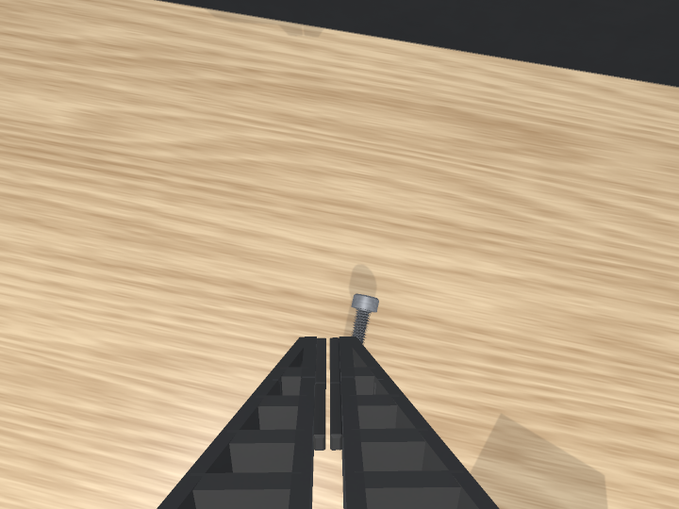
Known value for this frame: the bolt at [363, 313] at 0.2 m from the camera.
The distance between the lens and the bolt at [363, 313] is 0.2 m.
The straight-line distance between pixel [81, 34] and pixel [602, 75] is 0.268 m.
